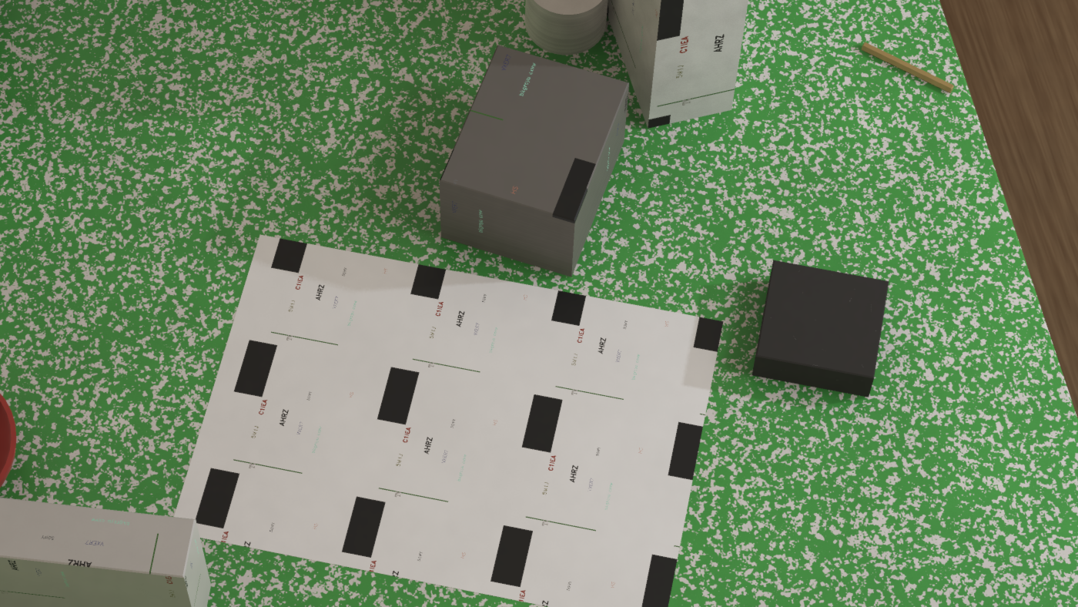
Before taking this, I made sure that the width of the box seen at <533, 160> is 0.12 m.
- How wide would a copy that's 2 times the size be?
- 0.24 m
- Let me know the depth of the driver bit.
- 1.94 m
